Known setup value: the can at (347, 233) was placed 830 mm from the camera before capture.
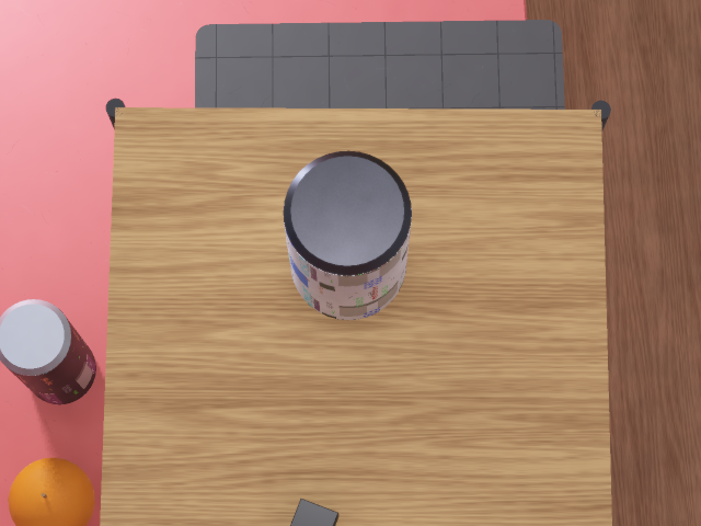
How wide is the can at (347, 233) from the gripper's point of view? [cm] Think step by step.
Distance = 83.0 cm (as stated)
Opposite edges: (286, 235), (409, 235)
Apparent size = 409 - 286 = 123 px
Focal length ≈ 1860 px
Physical size = distance × apparent size / focal length = 83.0 × 123 / 1860 = 5.5 cm
